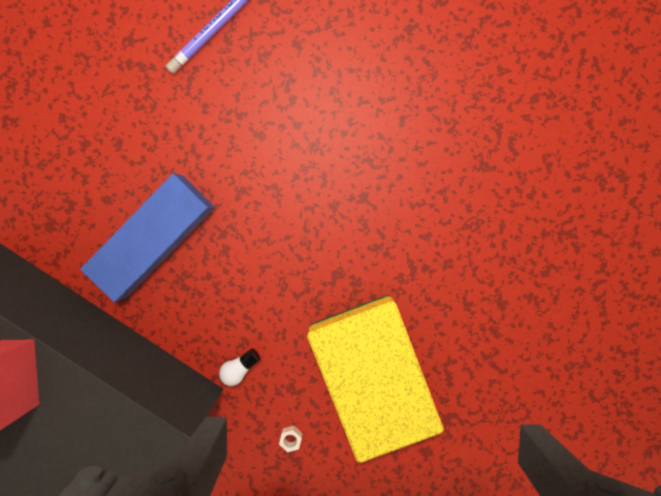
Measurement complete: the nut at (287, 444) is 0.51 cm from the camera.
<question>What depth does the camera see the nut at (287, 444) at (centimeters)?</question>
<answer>I think there's been a mix-up: it looks like 37.4 cm, not 0.51 cm.</answer>
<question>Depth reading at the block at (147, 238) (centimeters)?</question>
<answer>The block at (147, 238) sits about 34.3 cm away.</answer>
